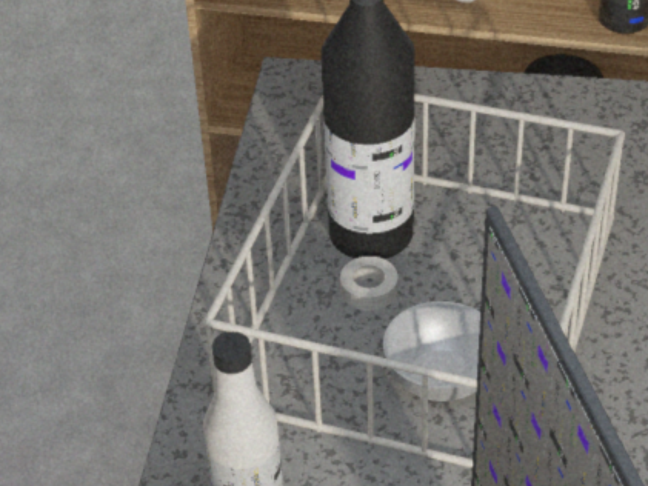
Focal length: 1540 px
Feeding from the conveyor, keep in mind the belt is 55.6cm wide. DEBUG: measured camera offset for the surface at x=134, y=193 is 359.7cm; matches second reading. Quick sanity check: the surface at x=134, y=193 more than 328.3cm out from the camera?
yes
